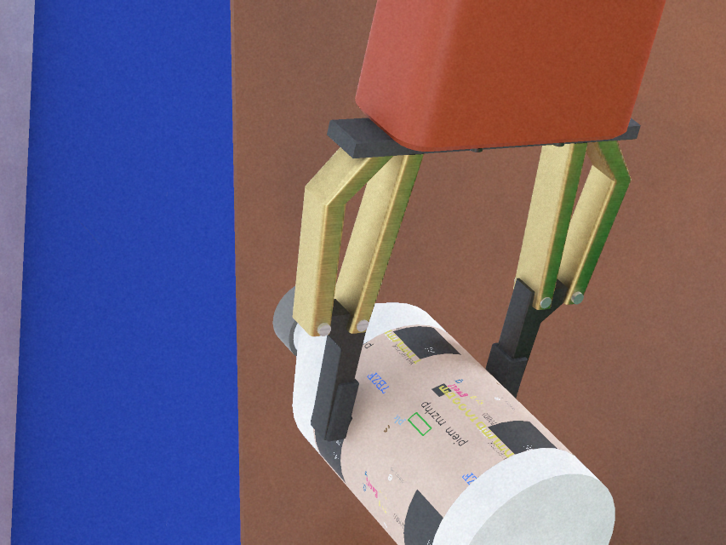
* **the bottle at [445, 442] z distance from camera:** 25.4 inches
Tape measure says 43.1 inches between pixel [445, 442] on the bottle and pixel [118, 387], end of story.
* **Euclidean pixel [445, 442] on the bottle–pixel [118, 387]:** 43.1 inches
